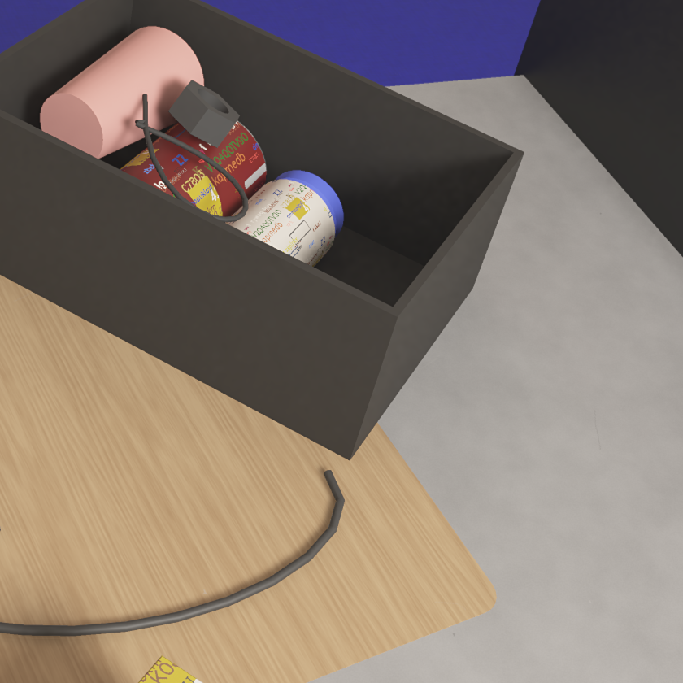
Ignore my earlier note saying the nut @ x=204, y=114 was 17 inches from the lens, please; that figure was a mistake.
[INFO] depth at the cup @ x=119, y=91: 33 inches.
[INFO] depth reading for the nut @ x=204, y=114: 33 inches.
